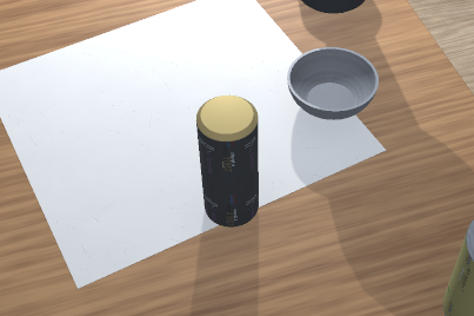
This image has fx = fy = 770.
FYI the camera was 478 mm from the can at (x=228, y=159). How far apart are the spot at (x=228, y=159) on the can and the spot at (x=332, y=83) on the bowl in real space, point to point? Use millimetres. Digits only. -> 176
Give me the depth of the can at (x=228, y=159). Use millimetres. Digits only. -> 478
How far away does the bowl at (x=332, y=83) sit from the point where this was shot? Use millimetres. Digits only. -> 621
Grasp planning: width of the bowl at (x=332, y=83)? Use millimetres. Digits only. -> 69
